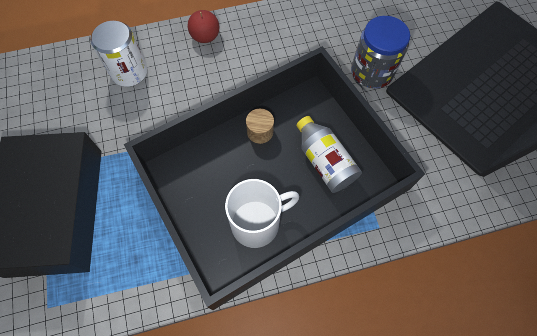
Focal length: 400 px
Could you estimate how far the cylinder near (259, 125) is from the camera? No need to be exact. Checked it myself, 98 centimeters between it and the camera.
According to the information above, 98 centimeters.
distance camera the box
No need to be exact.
85 centimeters from the camera.
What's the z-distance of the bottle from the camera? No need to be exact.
92 centimeters from the camera.
